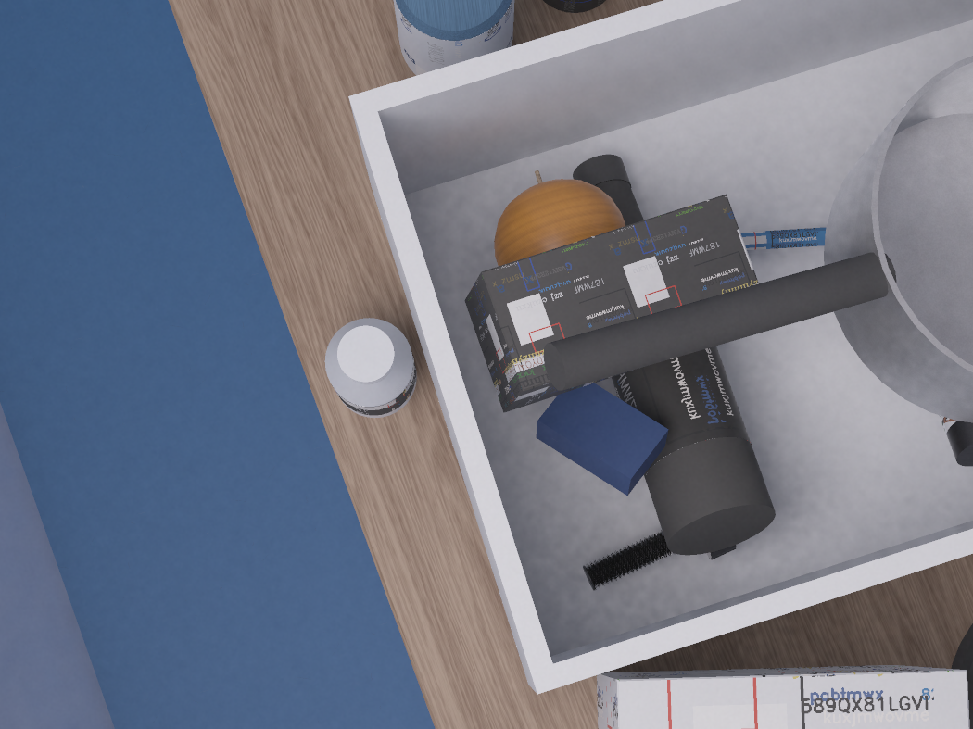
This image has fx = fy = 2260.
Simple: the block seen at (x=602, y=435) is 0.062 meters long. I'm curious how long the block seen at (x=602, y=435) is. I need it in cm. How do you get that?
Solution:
Actual size = 6.2 cm (from the question)
No estimate is needed, so the answer is 6.2 cm.
